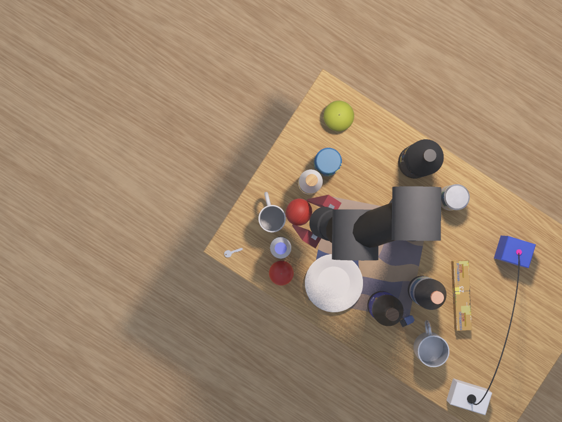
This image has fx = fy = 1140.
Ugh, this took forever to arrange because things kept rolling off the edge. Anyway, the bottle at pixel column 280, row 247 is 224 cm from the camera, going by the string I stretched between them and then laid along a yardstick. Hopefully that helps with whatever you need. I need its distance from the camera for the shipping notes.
224 cm
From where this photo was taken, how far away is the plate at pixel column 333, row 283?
About 237 cm
